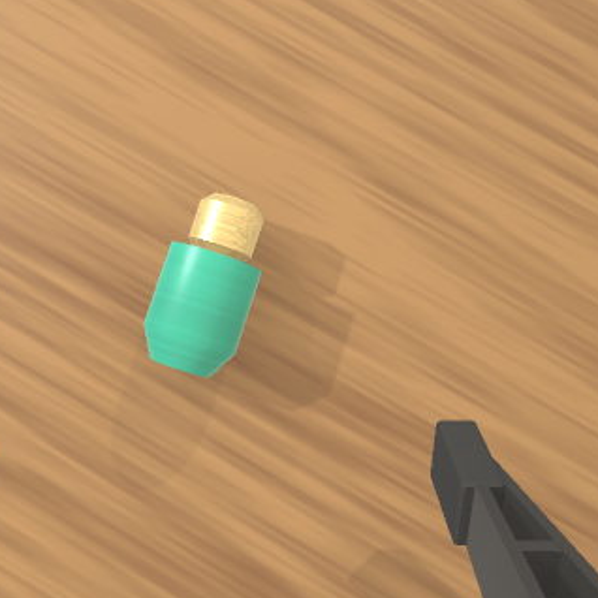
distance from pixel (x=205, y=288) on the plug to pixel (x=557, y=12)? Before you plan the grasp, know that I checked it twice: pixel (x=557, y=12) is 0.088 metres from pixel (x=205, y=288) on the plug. The distance from pixel (x=205, y=288) on the plug to pixel (x=557, y=12) is 0.088 metres.
